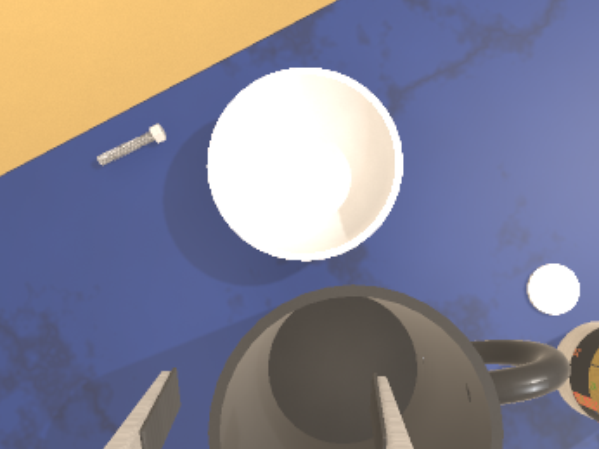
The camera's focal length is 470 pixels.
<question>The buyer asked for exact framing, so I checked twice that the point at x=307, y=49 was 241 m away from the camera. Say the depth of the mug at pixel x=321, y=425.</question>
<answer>It's about 211 mm away.</answer>
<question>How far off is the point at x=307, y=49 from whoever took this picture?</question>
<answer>241 m can't be right. It looks like about 241 mm.</answer>
